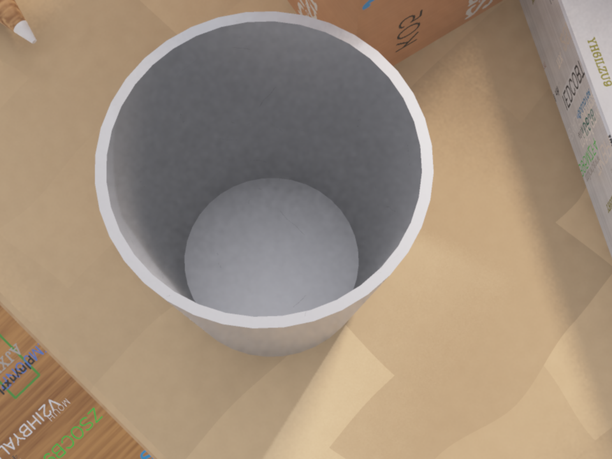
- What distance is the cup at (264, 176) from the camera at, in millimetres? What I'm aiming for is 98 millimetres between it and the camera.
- ~450 millimetres
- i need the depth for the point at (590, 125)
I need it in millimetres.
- ~432 millimetres
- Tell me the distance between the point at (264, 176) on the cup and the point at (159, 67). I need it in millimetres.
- ~87 millimetres
